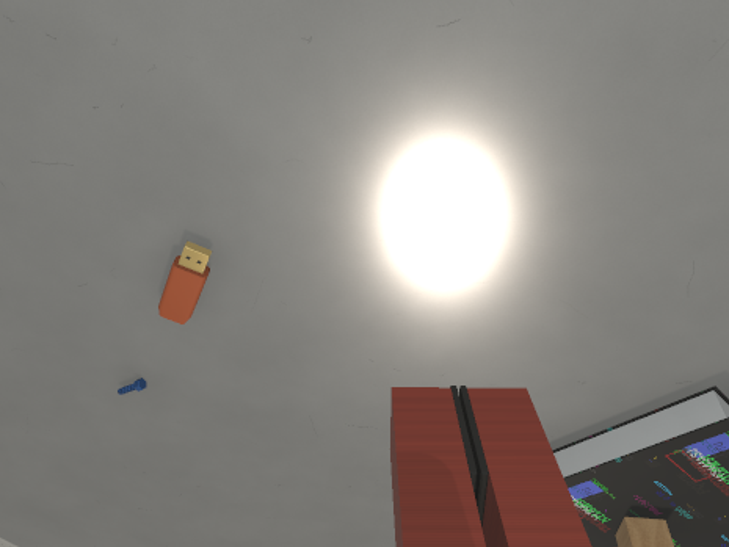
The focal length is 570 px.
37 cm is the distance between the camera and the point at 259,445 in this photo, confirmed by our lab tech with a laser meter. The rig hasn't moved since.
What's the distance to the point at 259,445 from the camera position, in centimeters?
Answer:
You said it's 37 cm.
